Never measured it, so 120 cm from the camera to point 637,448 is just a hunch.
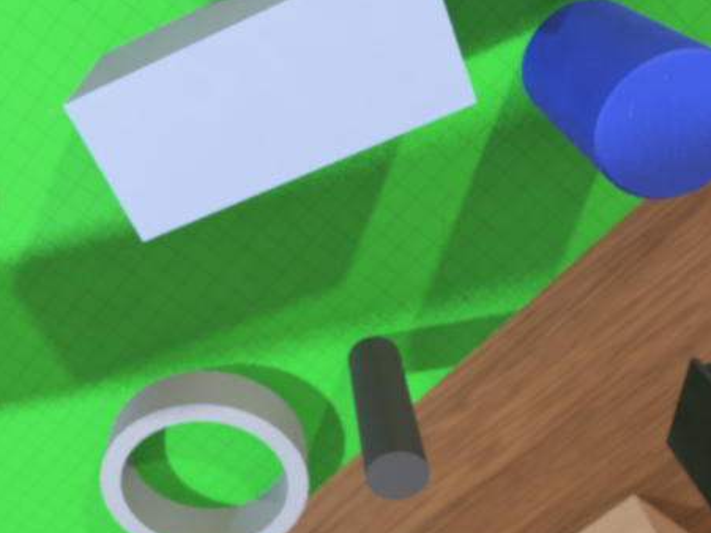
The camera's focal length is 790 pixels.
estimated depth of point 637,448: 148 cm
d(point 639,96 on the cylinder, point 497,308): 14 cm
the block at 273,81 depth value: 23 cm
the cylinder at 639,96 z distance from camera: 23 cm
